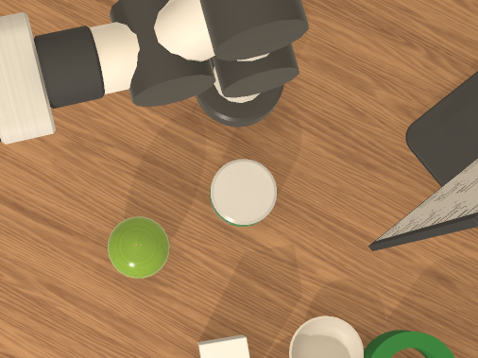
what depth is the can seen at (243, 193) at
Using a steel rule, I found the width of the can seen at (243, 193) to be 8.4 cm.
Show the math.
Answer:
Actual span ≈ 8.4 cm (your figure)
Endpoints: (210, 192), (276, 192)
Span in the image = 276 − 210 = 66 px
Focal length ≈ 740 px
Distance = focal length × actual span / span in the image = 740 × 8.4 / 66 = 94.2 cm
